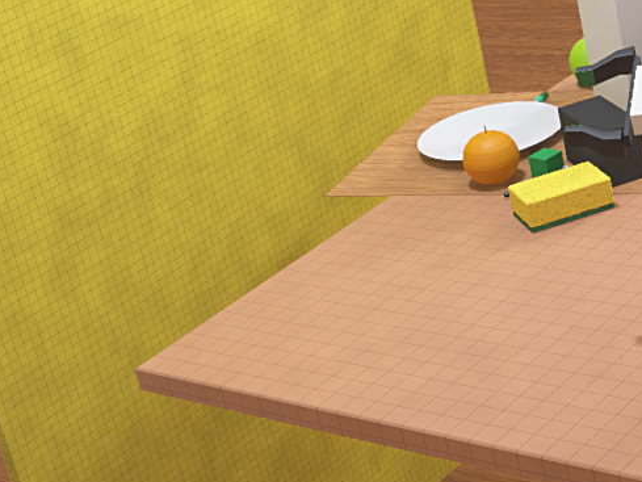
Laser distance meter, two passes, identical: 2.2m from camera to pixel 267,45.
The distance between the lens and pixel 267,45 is 2.2m.
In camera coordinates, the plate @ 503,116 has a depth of 2.1m.
